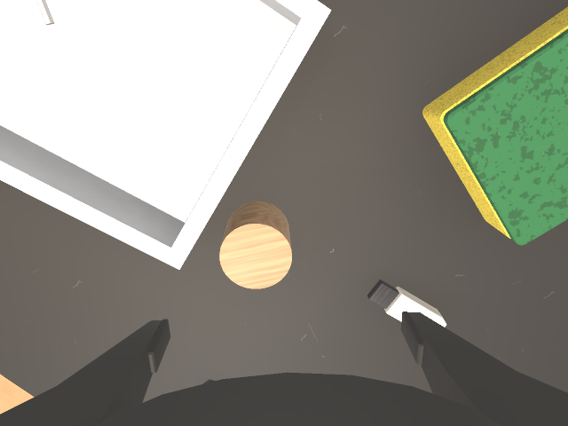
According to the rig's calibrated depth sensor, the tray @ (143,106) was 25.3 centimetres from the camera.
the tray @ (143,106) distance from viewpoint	25.3 centimetres.
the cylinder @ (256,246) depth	24.6 centimetres.
